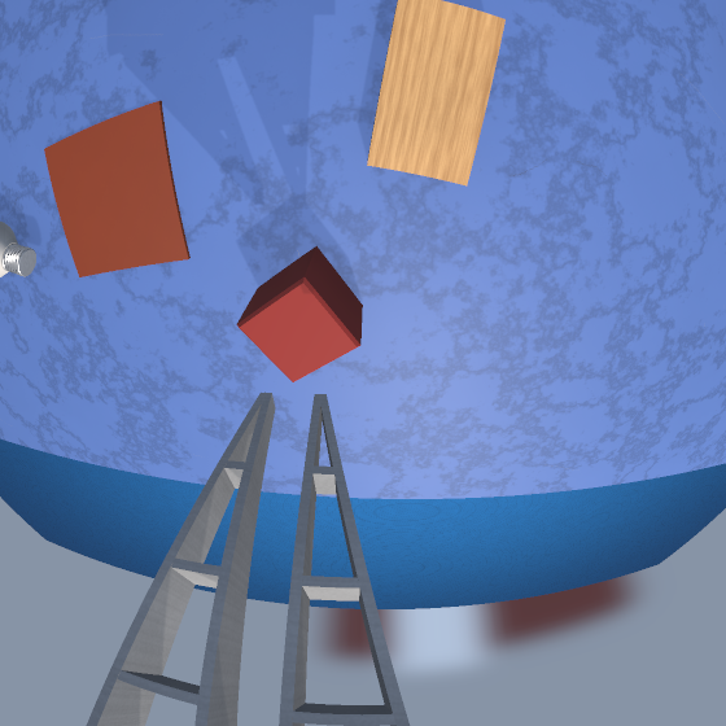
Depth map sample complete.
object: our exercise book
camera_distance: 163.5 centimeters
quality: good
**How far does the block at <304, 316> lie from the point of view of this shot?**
Maybe 13.9 centimeters.

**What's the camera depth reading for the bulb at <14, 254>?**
Estimated at 12.9 centimeters.

